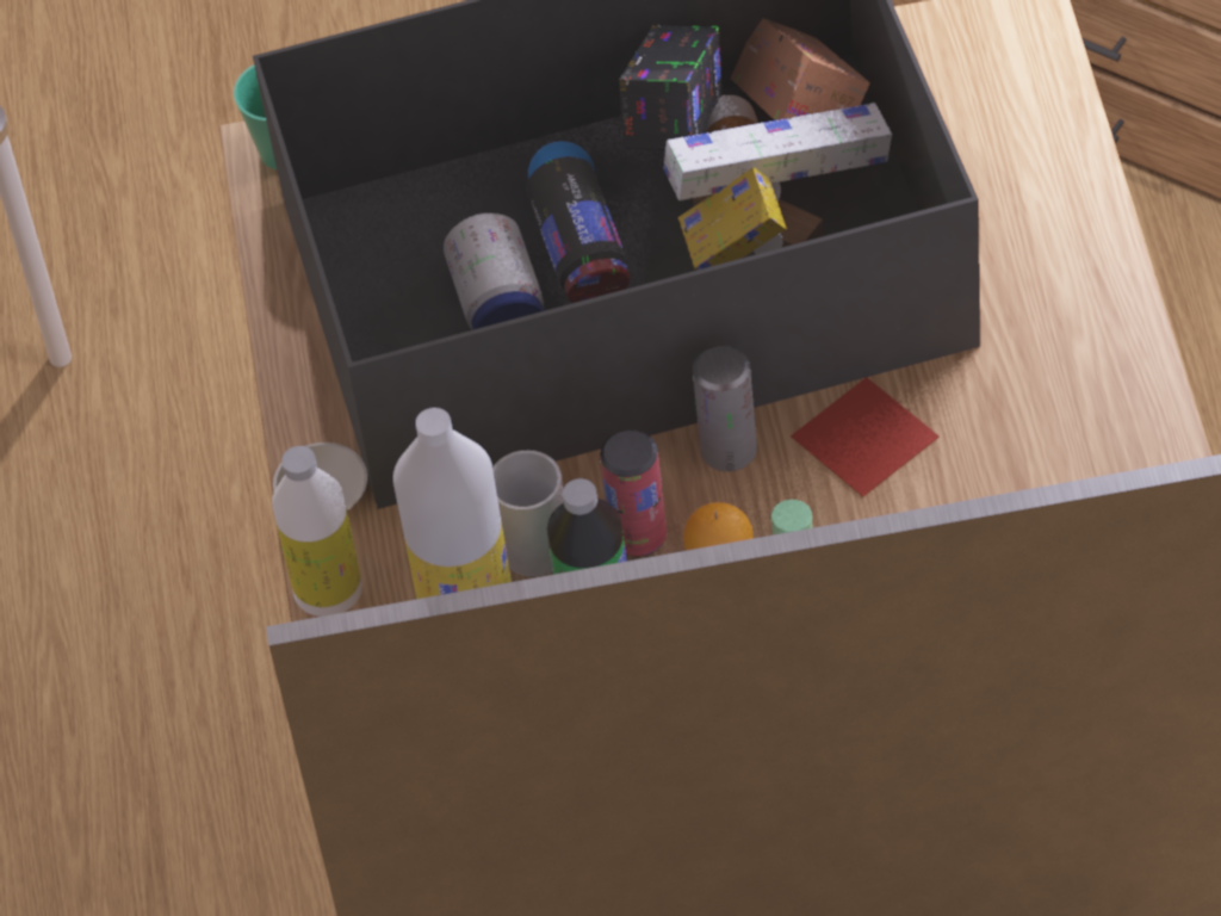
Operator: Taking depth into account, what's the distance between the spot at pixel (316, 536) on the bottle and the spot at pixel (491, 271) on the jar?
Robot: around 0.37 m
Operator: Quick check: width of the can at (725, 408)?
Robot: around 0.05 m
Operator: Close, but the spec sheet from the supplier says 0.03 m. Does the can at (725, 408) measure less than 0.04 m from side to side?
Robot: yep
